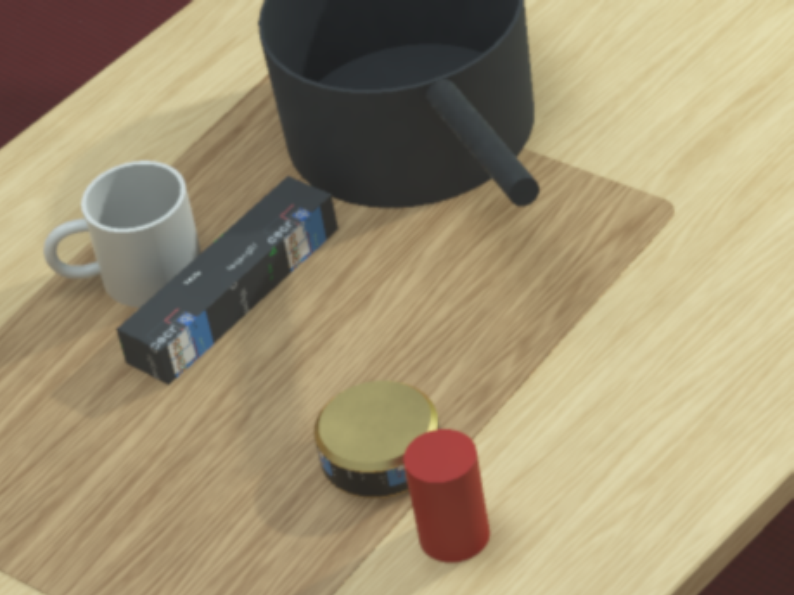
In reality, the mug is 0.1 metres wide.
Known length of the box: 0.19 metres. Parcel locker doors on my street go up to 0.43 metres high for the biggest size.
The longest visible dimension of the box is 0.19 metres.
